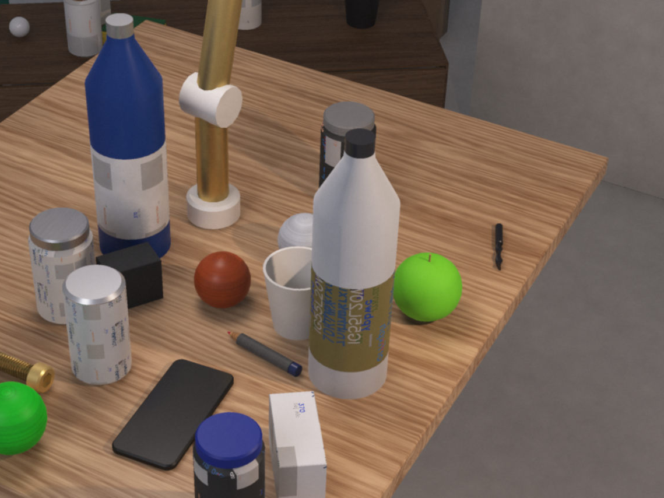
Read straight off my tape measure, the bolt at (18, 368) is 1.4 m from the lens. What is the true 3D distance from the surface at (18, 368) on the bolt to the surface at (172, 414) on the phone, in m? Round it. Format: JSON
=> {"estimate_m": 0.2}
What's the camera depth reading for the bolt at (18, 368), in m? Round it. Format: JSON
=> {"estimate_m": 1.4}
